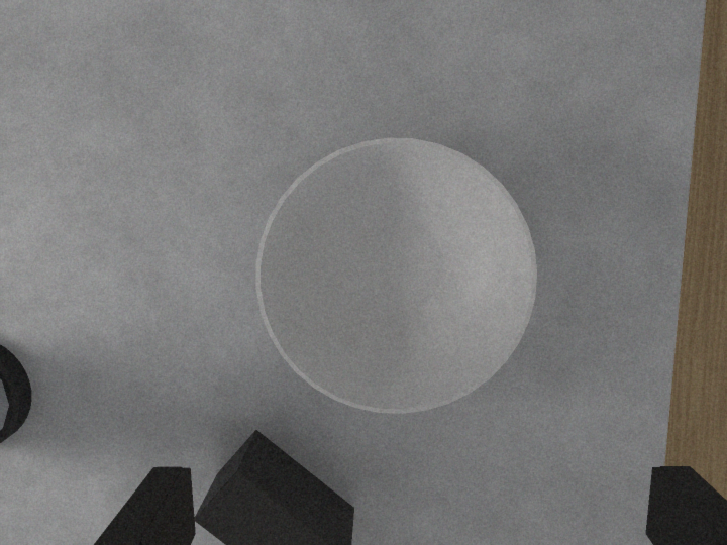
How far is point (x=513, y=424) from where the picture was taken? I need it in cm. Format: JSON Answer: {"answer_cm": 47}
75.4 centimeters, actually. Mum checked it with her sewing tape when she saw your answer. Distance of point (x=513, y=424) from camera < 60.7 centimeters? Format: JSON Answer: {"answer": false}
